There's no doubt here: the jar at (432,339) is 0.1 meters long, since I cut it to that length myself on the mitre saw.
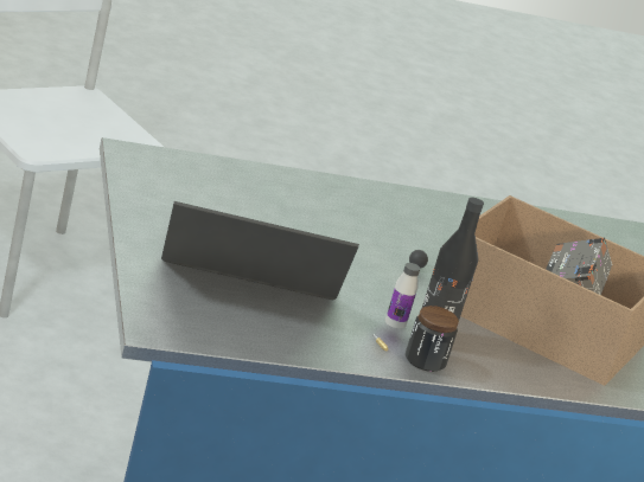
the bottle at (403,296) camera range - 2.92 meters.
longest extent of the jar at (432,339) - 0.1 meters.
